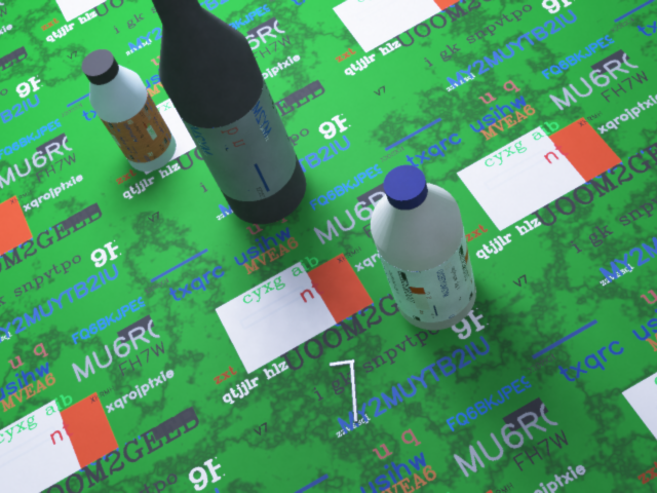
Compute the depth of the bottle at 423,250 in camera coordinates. 766 mm
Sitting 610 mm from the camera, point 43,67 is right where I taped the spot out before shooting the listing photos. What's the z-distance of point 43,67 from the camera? 610 mm
